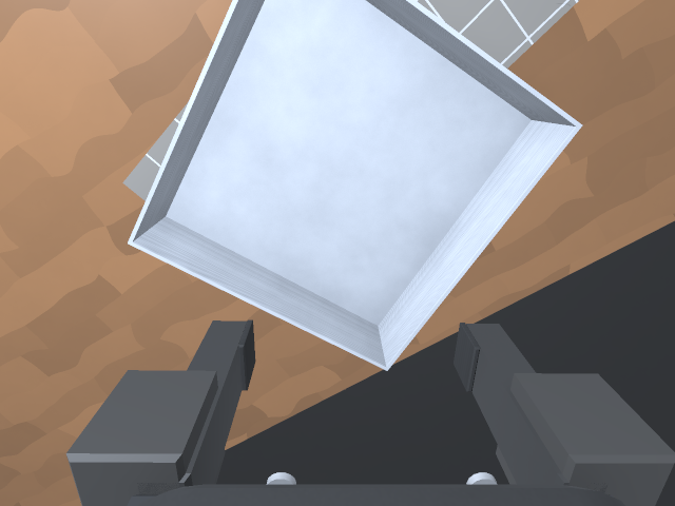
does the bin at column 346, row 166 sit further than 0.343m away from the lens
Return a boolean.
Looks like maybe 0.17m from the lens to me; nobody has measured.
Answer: True.
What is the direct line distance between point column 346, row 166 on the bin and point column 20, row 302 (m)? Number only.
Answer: 0.426
